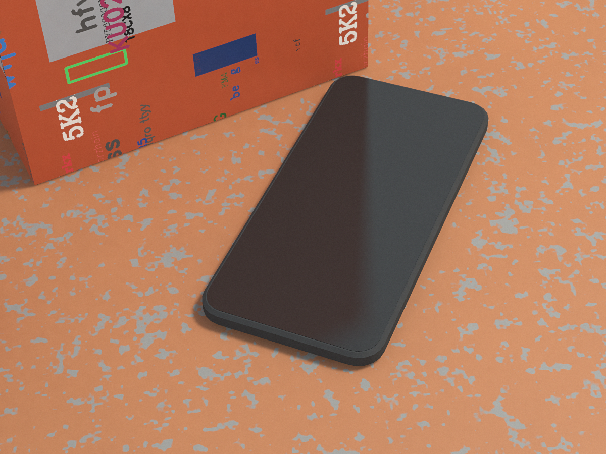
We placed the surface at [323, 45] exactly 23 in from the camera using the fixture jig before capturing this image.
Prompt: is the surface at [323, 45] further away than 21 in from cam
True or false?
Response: true

